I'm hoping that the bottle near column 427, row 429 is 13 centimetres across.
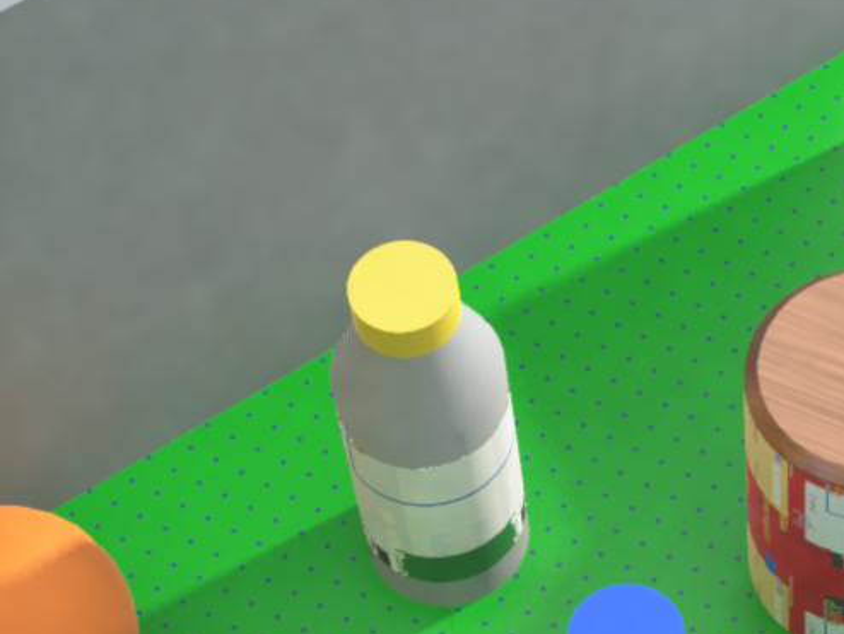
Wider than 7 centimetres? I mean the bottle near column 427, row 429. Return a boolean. False
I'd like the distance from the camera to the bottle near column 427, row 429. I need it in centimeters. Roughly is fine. About 94 centimetres.
